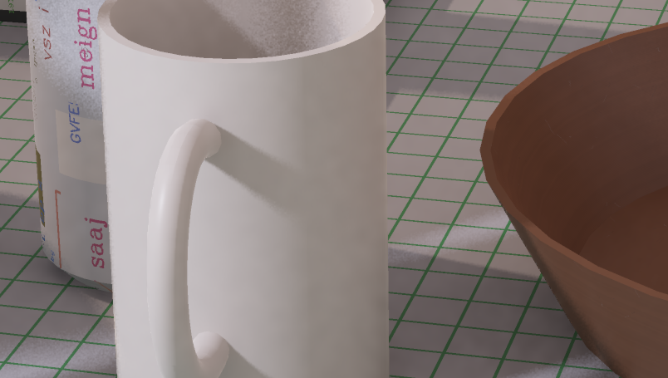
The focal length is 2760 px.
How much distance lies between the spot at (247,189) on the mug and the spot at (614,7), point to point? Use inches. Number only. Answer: 13.7
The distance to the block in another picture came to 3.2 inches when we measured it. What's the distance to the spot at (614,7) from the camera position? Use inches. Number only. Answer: 39.7
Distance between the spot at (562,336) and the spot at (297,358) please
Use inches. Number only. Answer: 3.6
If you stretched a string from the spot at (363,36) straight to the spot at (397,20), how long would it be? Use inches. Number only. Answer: 12.2
